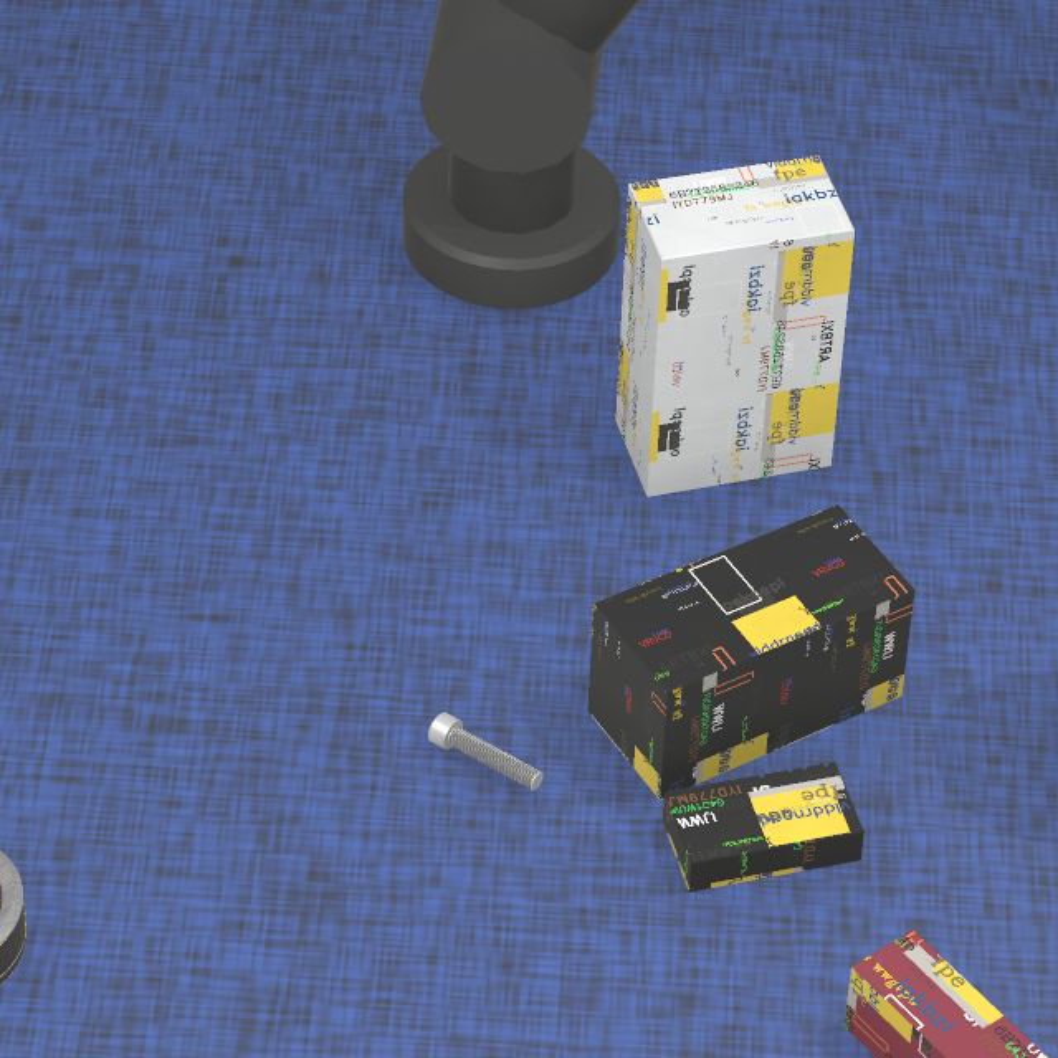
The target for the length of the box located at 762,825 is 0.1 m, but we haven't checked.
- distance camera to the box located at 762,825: 2.04 m
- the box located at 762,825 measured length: 0.09 m
